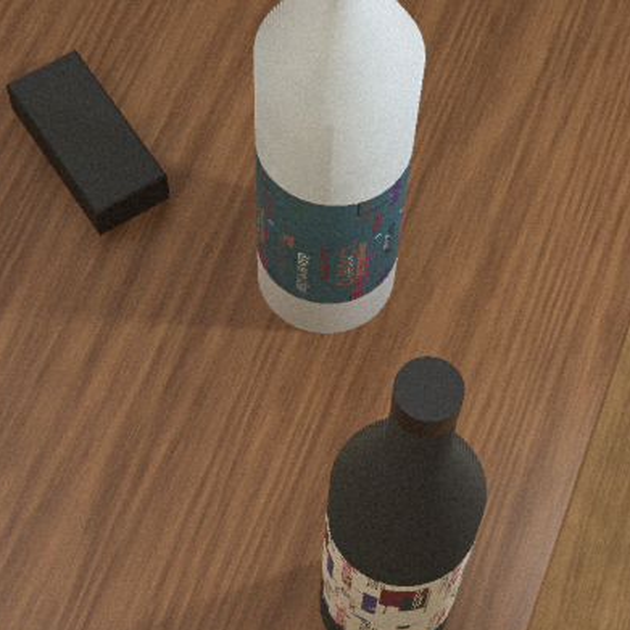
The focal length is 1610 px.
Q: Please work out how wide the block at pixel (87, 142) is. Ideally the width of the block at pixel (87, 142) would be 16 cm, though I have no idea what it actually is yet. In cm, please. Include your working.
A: Distance from the camera ≈ 104.1 cm
Edge pixels: (51, 166), (123, 116)
Apparent span = √((123 − 51)² + (166 − 116)²) = 88 px
Physical span = distance from the camera × apparent span ÷ focal length = 104.1 × 88 ÷ 1610 = 5.7 cm
